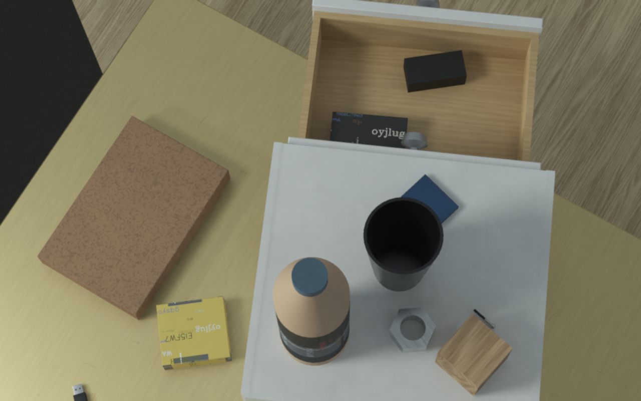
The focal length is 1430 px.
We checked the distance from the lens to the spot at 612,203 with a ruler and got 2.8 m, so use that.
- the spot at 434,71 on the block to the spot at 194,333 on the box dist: 0.46 m
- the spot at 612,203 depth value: 2.8 m
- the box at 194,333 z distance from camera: 1.77 m
